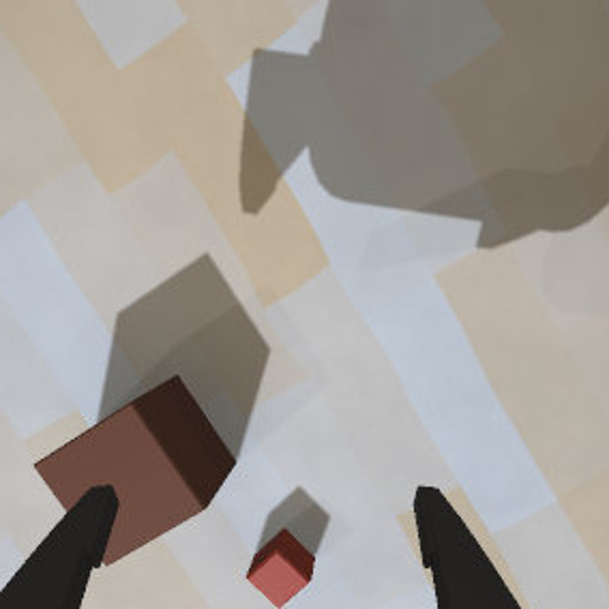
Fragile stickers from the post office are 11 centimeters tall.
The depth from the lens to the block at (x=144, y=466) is 16.6 centimeters.
